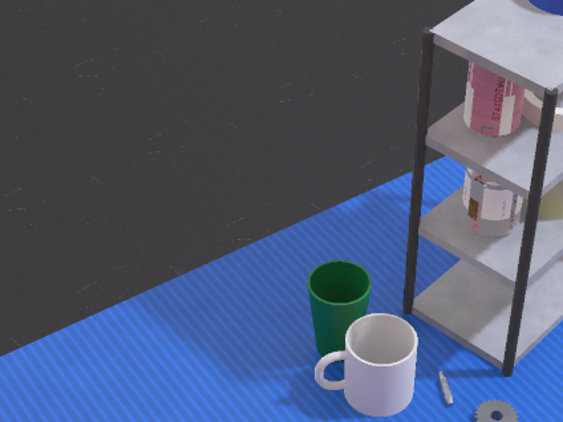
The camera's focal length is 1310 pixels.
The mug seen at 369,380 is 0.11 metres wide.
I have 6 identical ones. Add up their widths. 0.66 metres
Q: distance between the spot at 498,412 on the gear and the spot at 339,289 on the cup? about 0.28 metres
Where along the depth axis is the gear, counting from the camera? about 1.78 metres
